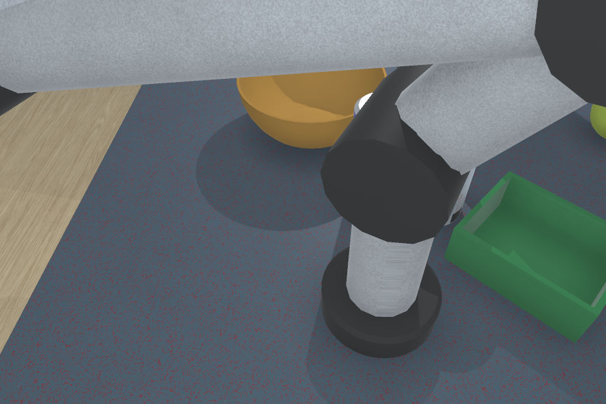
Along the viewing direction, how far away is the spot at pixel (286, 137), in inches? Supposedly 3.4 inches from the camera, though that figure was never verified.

Approx. 22.2 inches

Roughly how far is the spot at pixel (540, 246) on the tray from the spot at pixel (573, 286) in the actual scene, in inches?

Approx. 2 inches

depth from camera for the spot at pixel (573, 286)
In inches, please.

Approx. 18.7 inches

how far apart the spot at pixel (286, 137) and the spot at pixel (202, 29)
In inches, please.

Approx. 13.3 inches

